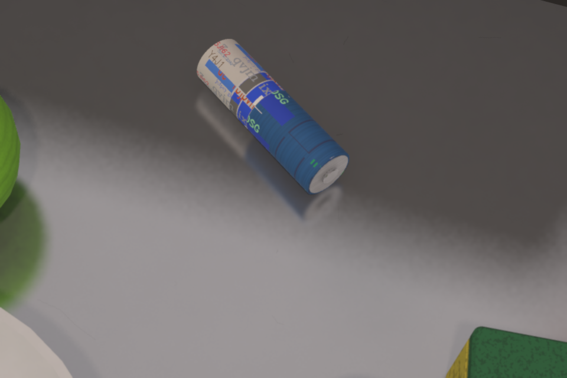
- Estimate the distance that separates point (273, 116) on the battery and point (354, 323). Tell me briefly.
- A string stretched from point (273, 116) on the battery to point (354, 323) would measure 3.3 inches.
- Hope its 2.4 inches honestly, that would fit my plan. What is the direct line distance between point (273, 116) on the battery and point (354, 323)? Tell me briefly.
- Straight-line distance, point (273, 116) on the battery to point (354, 323): 3.3 inches.
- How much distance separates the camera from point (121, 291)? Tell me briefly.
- The camera sees point (121, 291) at a depth of 11.9 inches.
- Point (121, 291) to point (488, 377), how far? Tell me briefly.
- Measured in 3D, the distance from point (121, 291) to point (488, 377) is 5 inches.
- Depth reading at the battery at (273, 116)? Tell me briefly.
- Seen from the camera, the battery at (273, 116) lies at a depth of 12.8 inches.
